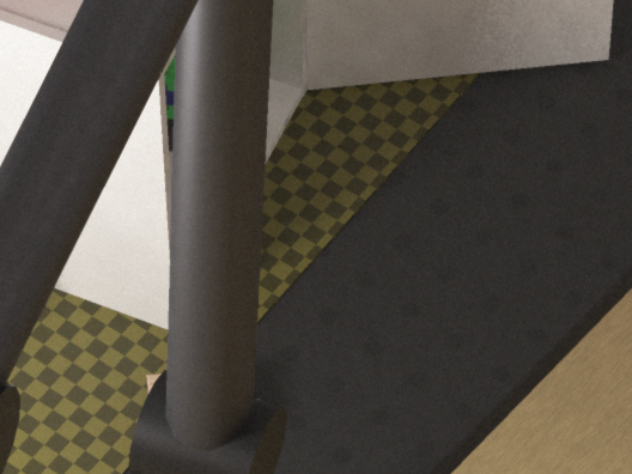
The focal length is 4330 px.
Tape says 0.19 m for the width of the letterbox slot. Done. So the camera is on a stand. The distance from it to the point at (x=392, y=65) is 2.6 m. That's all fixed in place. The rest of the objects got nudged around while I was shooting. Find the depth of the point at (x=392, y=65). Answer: 2.6 m
